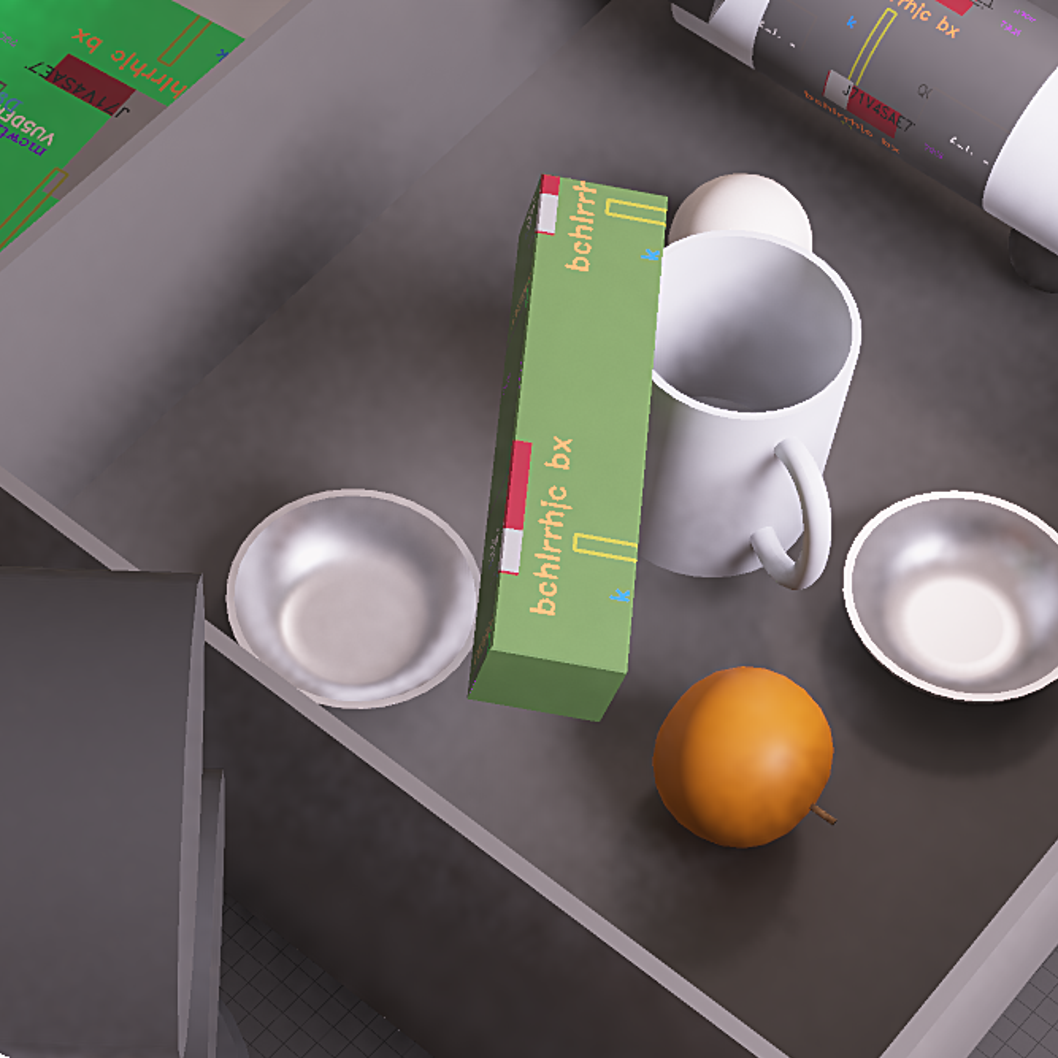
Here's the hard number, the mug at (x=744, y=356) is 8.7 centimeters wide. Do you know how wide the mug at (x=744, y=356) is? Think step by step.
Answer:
Real size ≈ 8.7 cm (from the question)
No estimate is needed, so the answer is 8.7 cm.
